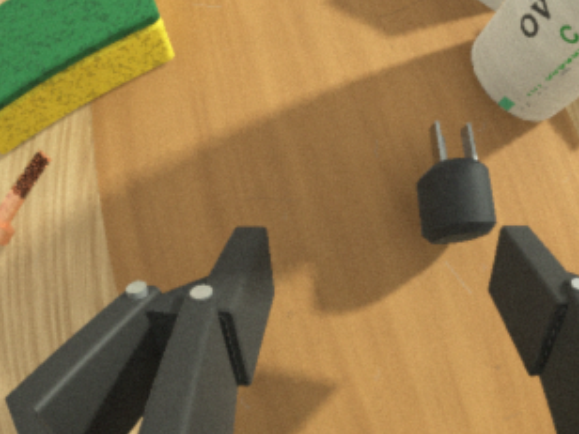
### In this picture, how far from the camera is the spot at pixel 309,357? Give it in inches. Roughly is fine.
5 inches

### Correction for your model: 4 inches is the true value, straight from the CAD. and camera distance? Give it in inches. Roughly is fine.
4 inches

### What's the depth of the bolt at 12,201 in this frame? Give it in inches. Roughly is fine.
4 inches

